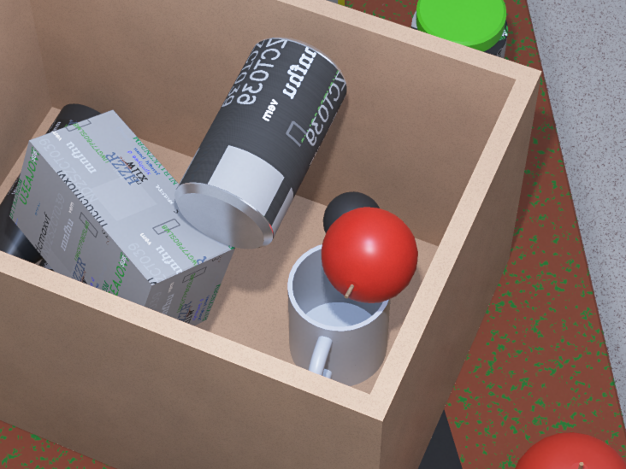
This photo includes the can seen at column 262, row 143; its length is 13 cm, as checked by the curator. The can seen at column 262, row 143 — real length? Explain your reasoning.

Actual size ≈ 13.0 cm (as stated)
So the length is 13.0 cm.
